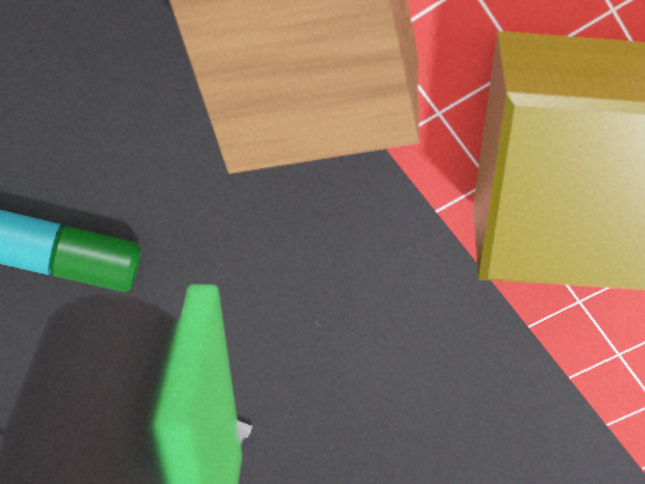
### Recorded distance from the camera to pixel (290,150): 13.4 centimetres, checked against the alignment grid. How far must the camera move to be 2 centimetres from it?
11.4 centimetres

